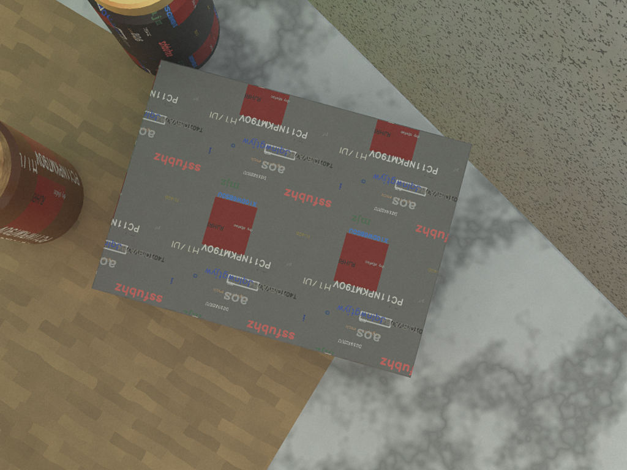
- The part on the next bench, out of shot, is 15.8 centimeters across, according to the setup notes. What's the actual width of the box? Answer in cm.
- around 21.2 centimeters
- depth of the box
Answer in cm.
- around 50.4 centimeters
